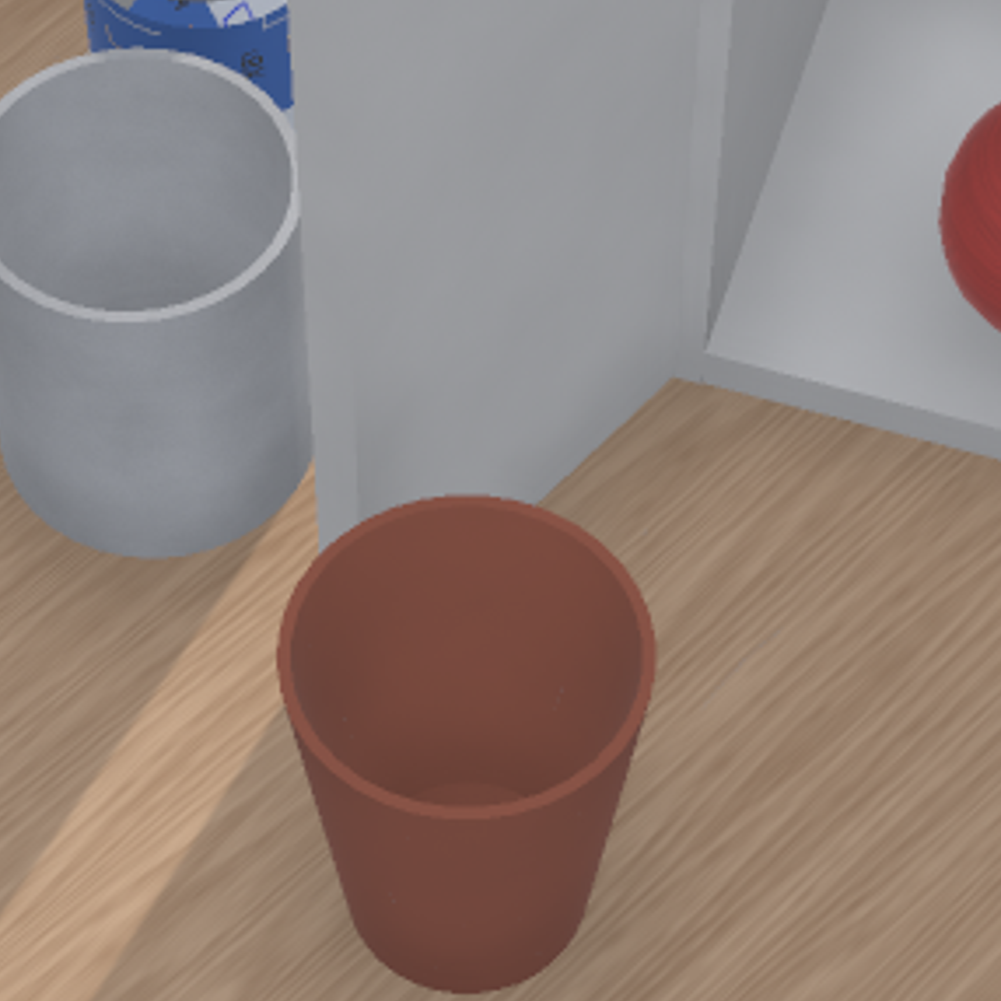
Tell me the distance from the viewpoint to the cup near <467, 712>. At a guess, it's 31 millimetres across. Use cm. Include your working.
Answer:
Physical size ≈ 7.8 cm
Opposite edges: (311, 790), (652, 684)
Apparent size = sqrt((652 - 311)^2 + (790 - 684)^2) = 357 px
Focal length ≈ 4200 px
Distance from the camera = focal length * physical size / apparent size = 4200 * 7.8 / 357 = 91.8 cm
